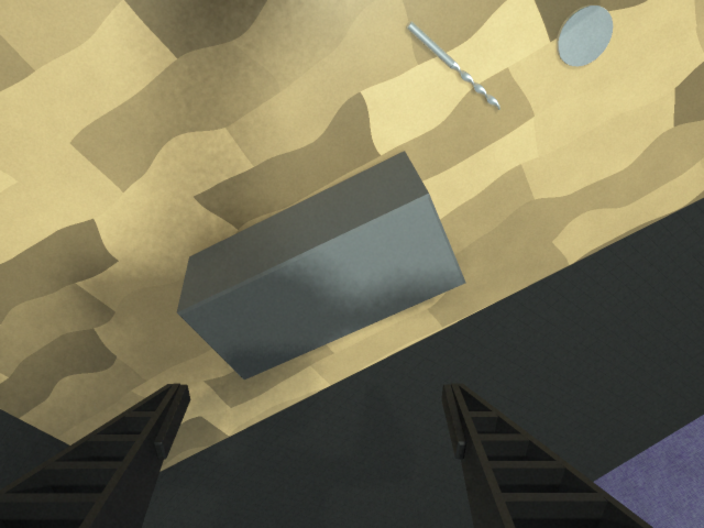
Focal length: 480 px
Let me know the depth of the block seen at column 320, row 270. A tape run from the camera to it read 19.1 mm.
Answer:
Roughly 19.1 cm. The 19.1 mm figure must have the wrong number or unit.
